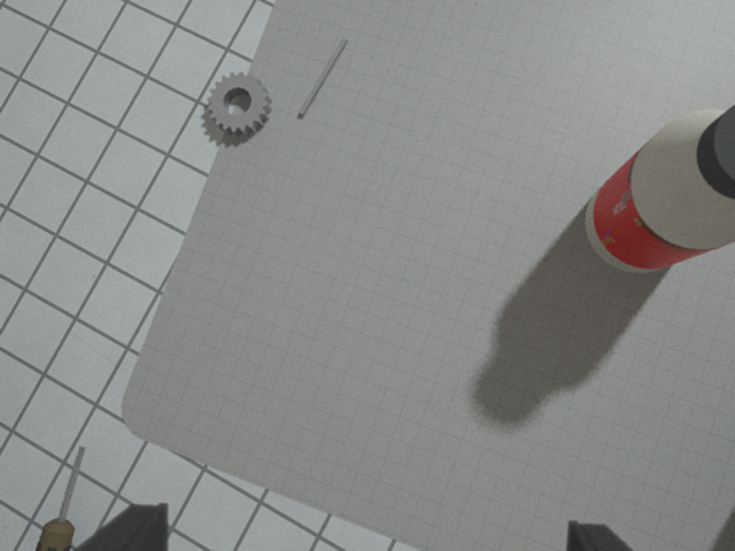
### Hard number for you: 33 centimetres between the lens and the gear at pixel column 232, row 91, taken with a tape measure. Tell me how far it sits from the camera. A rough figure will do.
33 centimetres

